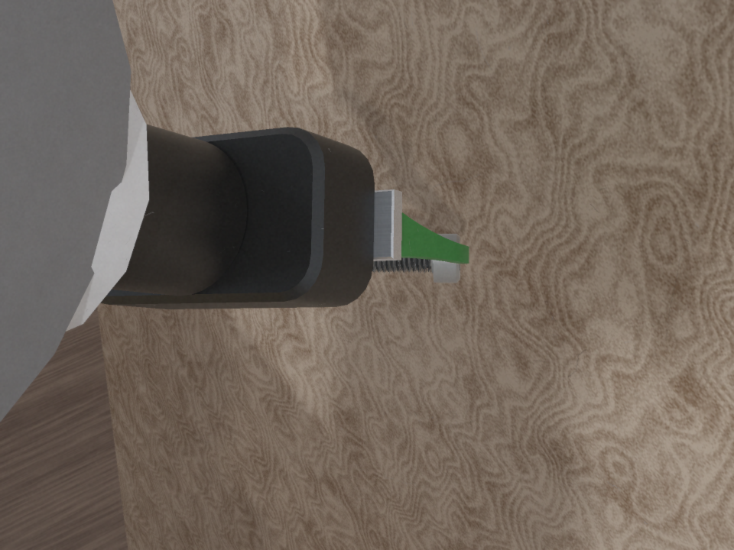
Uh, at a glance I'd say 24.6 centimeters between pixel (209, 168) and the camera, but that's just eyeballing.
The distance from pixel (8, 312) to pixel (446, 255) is 20.1 centimeters.
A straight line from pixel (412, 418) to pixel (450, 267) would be 19.3 centimeters long.
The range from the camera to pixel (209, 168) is 29.4 centimeters.
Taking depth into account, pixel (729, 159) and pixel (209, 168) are 16.1 centimeters apart.
